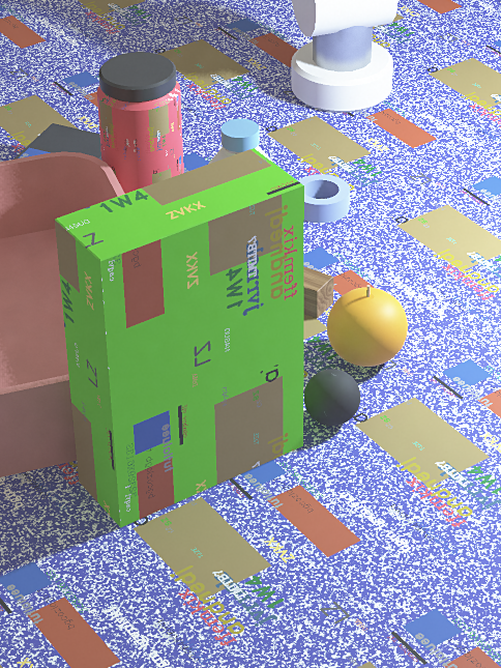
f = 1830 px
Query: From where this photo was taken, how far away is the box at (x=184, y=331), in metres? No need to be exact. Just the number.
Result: 1.2
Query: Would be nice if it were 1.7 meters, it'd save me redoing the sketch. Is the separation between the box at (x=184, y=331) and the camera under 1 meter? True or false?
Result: False.
